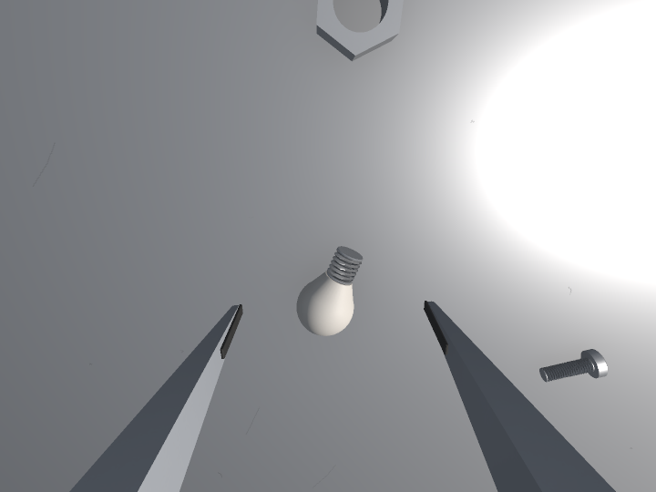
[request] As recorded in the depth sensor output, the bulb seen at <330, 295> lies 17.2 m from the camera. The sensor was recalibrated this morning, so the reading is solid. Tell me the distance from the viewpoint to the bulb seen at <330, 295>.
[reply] About 17.2 centimeters, going by the photo. Is 17.2 m a typo?
